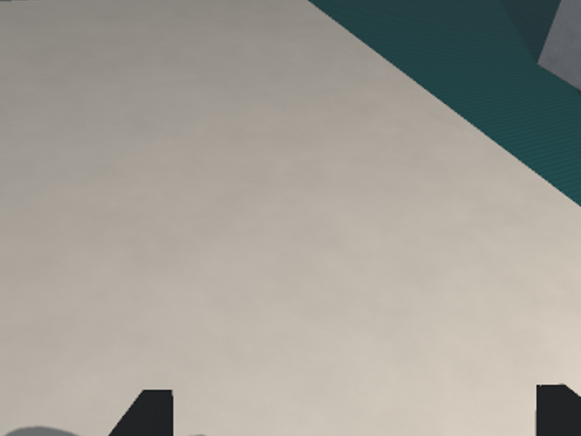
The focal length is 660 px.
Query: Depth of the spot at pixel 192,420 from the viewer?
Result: The depth is 0.482 m.
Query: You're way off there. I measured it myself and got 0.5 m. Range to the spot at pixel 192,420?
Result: That's 0.5 m.
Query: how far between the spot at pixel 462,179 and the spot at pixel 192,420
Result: It comes to 0.468 m.
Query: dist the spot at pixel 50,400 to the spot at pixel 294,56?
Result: 0.679 m
